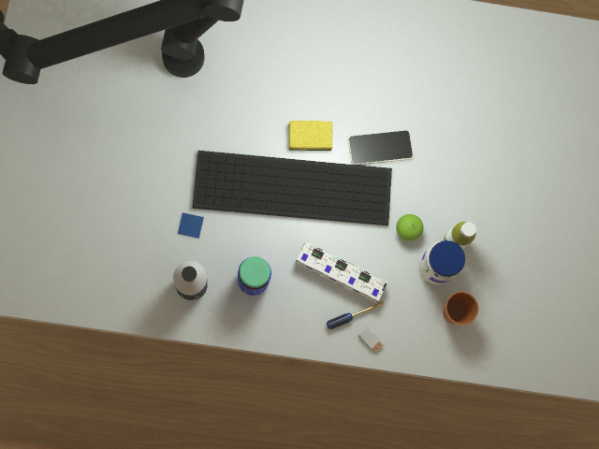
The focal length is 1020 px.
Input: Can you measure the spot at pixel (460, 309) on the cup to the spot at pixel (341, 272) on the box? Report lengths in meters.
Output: 0.28 m.
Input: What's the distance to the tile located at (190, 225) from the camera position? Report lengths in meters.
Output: 2.23 m.
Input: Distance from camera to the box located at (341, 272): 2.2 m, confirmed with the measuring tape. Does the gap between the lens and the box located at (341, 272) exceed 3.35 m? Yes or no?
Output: No.
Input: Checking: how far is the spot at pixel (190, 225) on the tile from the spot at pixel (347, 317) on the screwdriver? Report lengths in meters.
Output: 0.4 m.
